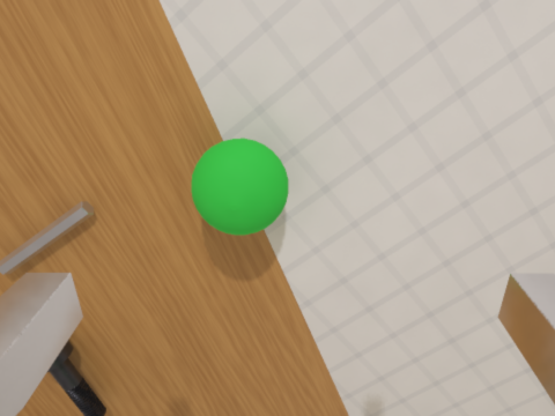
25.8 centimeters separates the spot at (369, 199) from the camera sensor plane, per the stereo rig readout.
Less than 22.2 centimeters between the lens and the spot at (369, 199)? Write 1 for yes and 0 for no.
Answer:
0
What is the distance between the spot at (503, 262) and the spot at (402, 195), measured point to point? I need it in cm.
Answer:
8.7 centimeters
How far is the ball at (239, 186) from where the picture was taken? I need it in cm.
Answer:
20.3 centimeters
